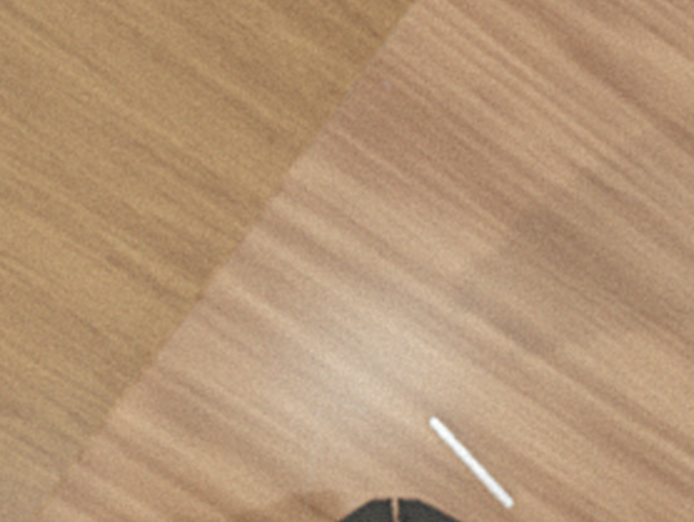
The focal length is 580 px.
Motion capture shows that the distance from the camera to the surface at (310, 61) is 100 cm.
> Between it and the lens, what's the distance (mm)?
1000
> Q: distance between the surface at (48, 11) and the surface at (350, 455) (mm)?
993
